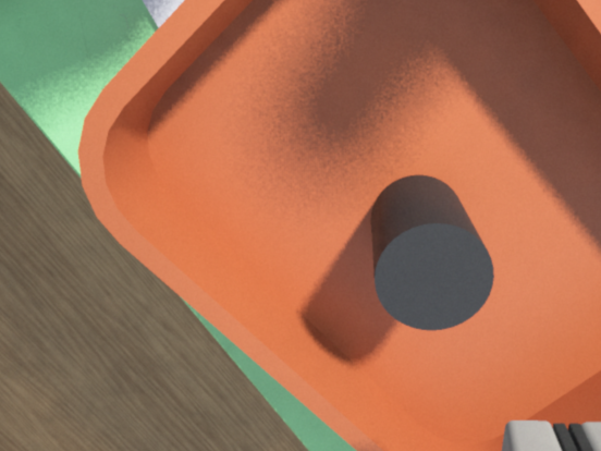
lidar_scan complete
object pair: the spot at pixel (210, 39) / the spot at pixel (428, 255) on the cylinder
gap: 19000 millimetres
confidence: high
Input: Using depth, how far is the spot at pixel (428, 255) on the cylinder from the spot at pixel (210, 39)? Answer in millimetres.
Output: It looks closer to 95 millimetres, so I'd double-check that 19000 millimetres.
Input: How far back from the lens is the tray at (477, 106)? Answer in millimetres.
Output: 176 millimetres
